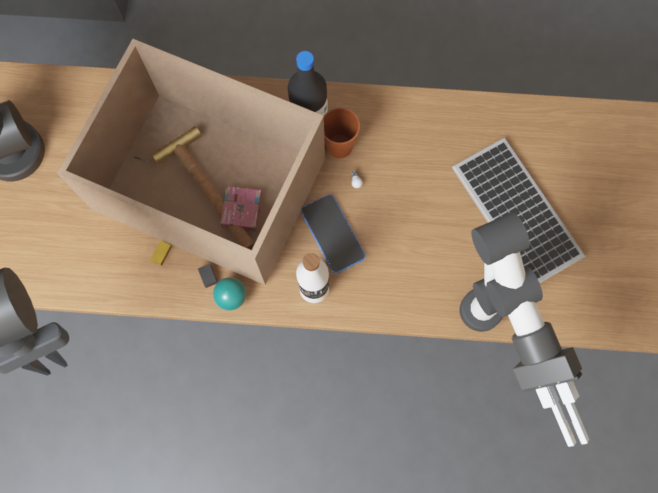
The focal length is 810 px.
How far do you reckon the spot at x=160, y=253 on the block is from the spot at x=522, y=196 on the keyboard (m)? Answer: About 0.75 metres apart.
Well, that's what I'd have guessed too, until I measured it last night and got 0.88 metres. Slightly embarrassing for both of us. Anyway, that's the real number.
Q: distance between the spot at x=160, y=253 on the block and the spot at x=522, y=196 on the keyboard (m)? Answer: 0.88 metres
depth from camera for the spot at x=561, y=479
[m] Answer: It's 2.64 metres away.
